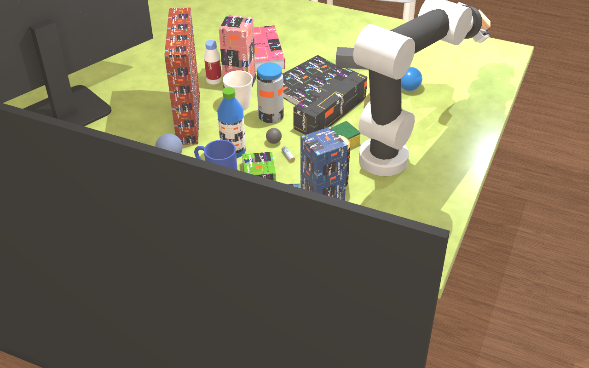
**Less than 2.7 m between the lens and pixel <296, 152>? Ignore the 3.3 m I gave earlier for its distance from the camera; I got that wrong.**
Yep.

